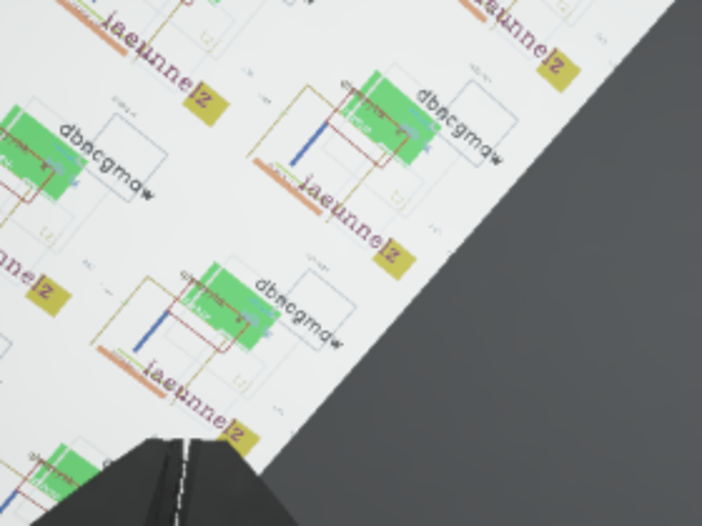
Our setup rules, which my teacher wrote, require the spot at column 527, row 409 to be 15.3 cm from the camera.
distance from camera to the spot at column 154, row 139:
18.3 cm
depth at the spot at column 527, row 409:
22.6 cm
